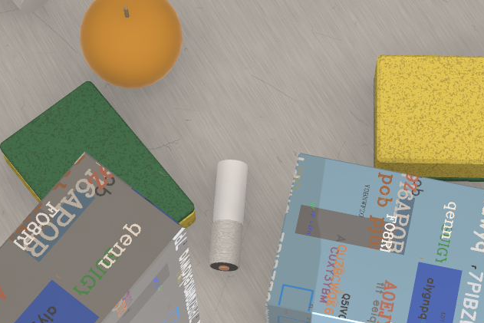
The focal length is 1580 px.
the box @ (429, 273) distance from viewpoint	87.2 cm
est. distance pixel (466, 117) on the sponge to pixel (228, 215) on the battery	15.3 cm
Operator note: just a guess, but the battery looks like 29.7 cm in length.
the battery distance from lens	93.8 cm
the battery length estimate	6.7 cm
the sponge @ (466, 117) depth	93.7 cm
